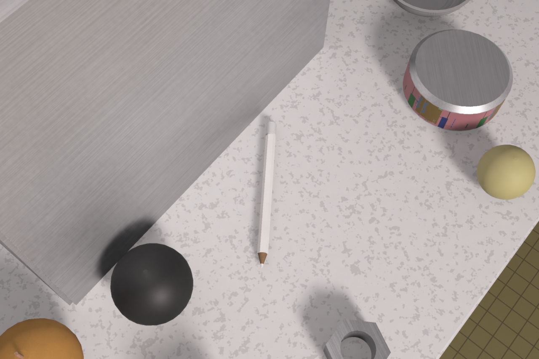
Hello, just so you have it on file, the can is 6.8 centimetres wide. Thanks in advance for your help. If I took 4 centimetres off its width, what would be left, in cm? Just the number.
2.8

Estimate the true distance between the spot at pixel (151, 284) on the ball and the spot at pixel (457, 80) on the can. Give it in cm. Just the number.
23.9

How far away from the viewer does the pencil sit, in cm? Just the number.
40.5

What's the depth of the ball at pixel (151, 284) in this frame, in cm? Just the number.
33.7

